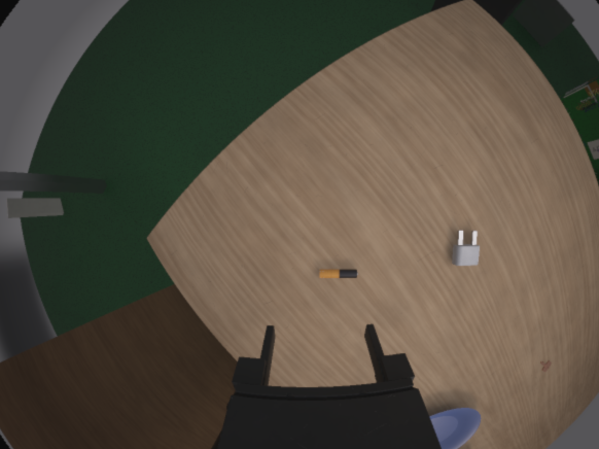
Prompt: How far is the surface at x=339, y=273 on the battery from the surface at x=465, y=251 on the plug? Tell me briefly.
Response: Roughly 15.8 centimeters in a straight line.

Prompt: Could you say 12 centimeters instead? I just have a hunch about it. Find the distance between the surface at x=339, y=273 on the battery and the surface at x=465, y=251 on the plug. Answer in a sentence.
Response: That's roughly 15.8 centimeters.

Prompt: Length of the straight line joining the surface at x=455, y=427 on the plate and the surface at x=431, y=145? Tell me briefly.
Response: About 50.4 centimeters.

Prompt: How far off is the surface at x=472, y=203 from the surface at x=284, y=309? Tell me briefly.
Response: Around 28.1 centimeters.

